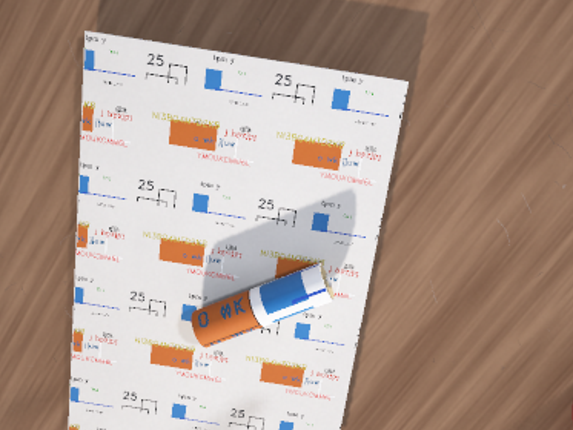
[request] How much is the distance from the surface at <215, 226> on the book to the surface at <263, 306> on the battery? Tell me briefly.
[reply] About 4.4 centimeters apart.
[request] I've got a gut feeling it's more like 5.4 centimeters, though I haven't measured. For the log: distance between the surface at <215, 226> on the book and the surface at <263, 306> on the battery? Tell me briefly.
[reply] Just about 4.4 centimeters.
